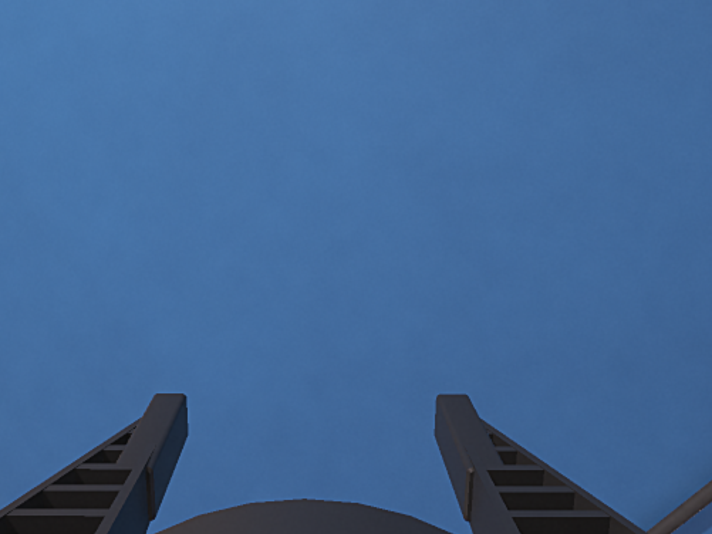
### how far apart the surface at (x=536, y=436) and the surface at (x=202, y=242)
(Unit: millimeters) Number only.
150

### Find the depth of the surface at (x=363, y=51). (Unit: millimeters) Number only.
238

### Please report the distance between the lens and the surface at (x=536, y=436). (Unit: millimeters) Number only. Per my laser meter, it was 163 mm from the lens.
163

